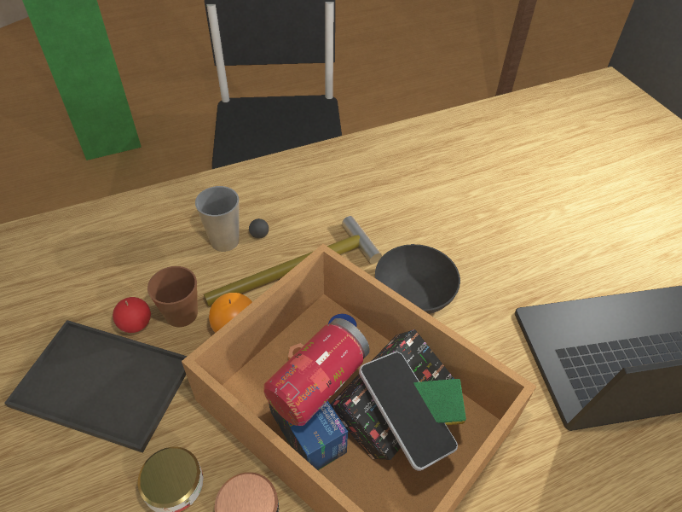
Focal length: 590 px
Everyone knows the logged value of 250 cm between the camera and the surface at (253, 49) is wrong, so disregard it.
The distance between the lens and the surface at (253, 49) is 200.7 cm.
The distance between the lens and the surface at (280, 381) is 77.3 cm.
